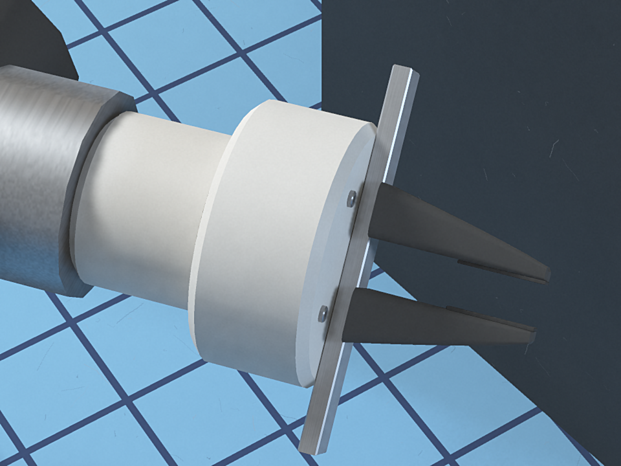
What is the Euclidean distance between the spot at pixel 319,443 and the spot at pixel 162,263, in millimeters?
roughly 70 mm
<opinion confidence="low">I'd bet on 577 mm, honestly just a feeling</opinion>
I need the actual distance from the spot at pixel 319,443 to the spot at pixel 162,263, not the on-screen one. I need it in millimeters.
roughly 70 mm
